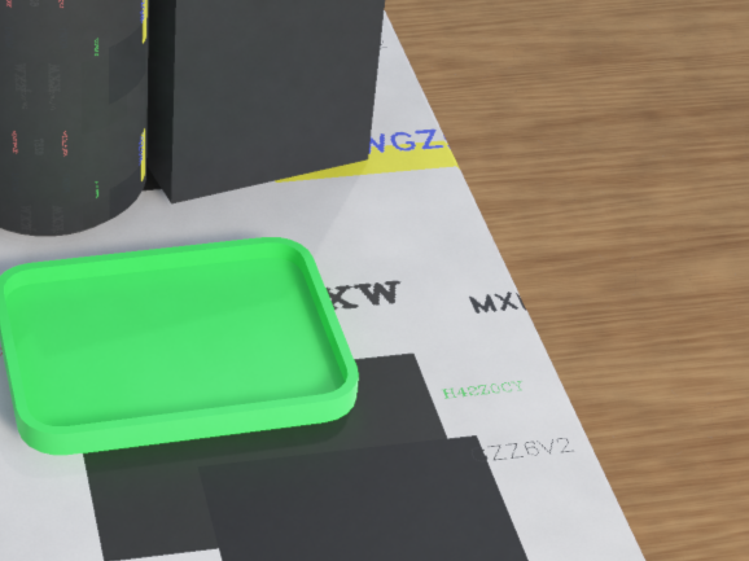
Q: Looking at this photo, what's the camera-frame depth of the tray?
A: ~70.8 centimetres
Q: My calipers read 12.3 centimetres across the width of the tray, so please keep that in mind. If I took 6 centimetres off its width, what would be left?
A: 6.3 centimetres
